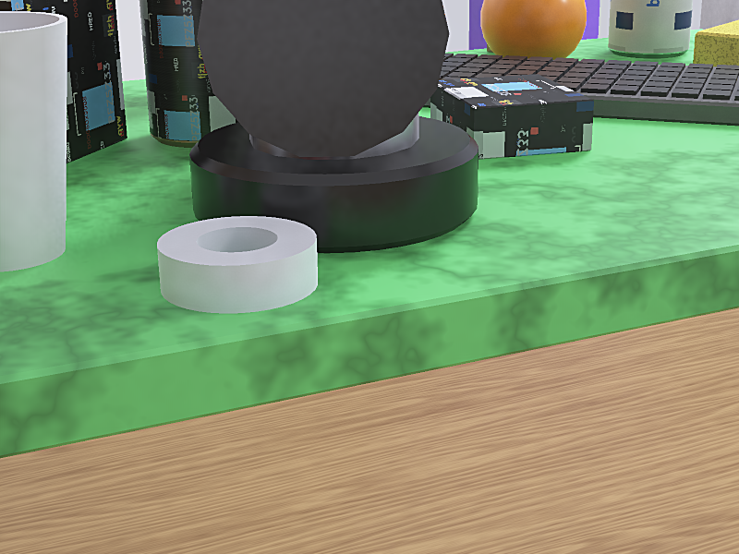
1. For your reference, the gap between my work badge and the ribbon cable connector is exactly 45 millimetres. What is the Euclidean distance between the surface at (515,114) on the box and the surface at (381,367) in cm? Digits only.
24.7
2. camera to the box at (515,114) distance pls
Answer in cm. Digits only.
64.9
